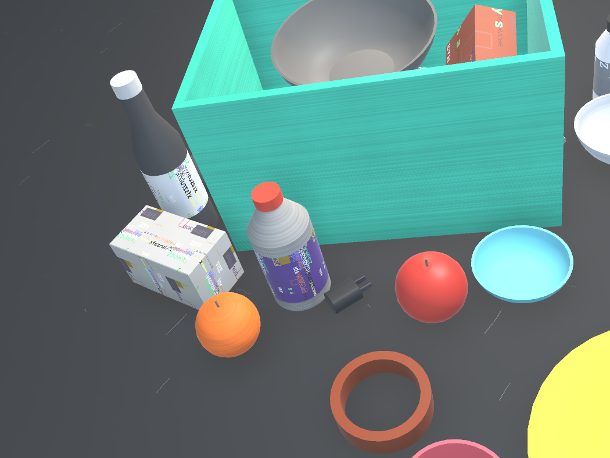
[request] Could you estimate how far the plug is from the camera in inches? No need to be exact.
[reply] Around 30 in.
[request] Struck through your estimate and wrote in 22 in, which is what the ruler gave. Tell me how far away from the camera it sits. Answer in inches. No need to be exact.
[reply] 22 in.
